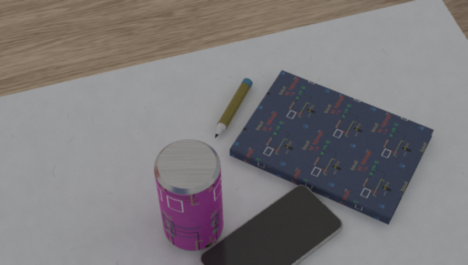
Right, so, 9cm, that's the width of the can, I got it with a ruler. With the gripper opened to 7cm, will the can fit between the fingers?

no

